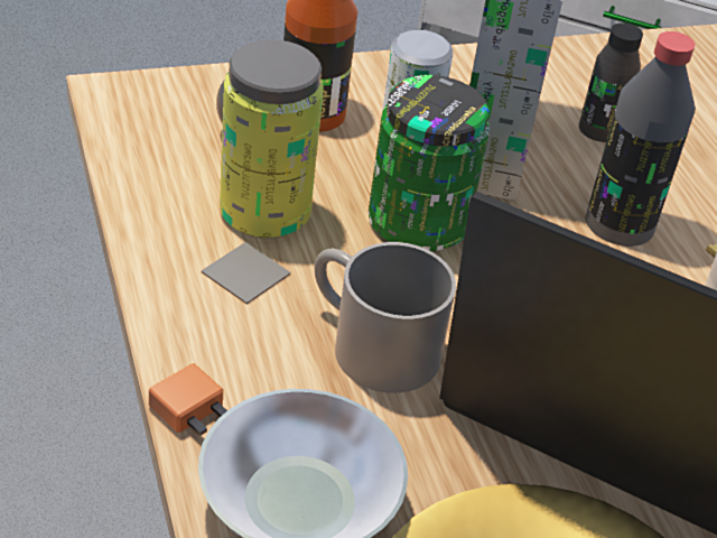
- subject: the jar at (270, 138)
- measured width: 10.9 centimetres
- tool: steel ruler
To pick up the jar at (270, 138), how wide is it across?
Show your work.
Actual size = 10.9 cm (as stated)
There's nothing to calculate: the width is 10.9 cm.
